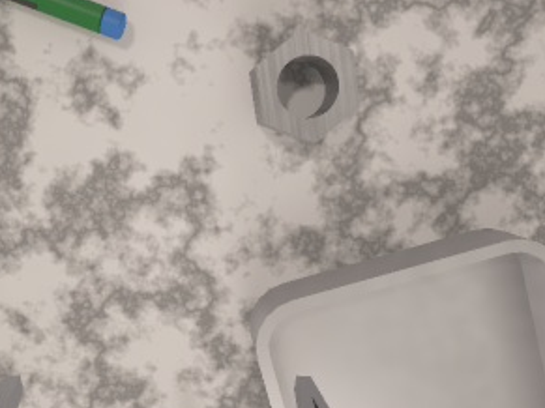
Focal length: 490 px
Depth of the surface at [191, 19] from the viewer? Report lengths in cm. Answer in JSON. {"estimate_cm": 20.4}
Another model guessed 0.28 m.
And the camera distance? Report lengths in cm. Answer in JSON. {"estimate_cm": 20.4}
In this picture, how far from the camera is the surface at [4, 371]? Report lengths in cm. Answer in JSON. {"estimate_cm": 21.2}
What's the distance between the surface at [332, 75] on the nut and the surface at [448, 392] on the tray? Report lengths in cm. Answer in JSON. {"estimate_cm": 15.4}
